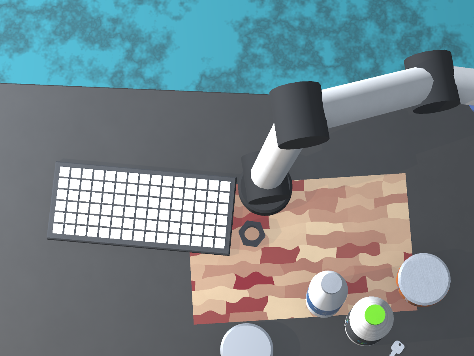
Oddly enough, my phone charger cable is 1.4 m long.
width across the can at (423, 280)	0.08 m
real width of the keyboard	0.13 m
